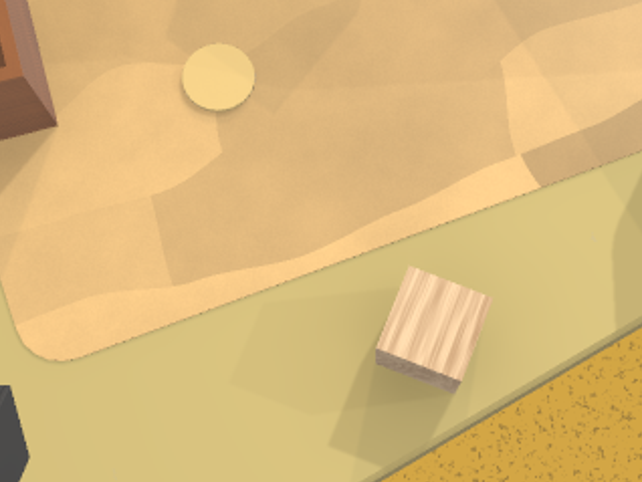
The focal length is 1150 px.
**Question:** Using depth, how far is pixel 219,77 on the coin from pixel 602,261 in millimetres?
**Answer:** 143 millimetres

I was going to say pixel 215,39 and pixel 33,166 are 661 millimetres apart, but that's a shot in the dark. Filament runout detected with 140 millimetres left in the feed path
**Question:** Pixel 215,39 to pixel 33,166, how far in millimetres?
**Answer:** 74 millimetres

